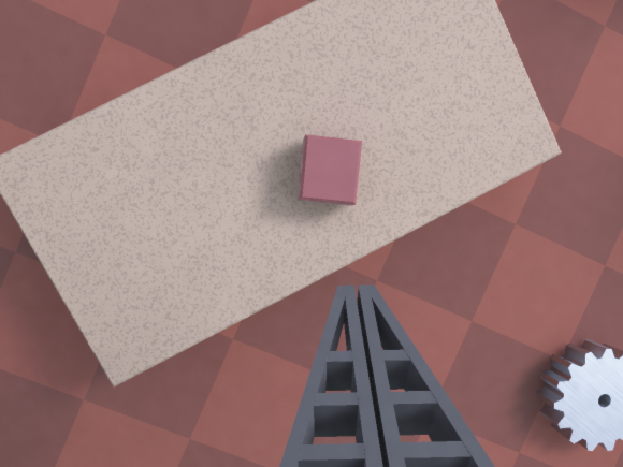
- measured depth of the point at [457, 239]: 7.9 inches
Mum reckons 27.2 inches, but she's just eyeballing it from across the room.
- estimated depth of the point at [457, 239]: 7.9 inches
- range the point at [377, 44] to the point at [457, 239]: 3.8 inches
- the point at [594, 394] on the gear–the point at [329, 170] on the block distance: 6.5 inches
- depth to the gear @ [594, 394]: 7.8 inches
